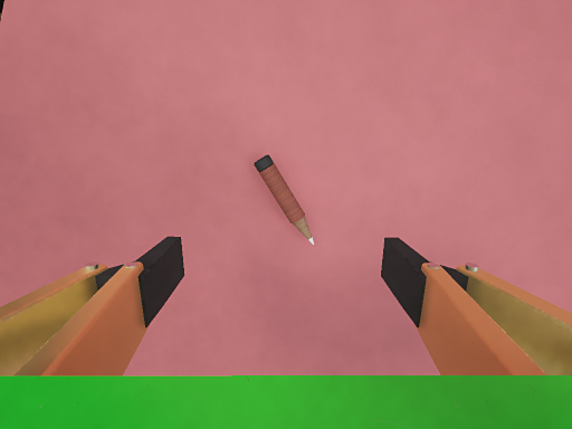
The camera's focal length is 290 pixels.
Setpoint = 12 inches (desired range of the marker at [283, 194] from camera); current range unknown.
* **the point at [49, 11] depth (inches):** 8.1
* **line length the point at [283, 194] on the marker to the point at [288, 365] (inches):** 7.1
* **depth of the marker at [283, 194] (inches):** 9.1
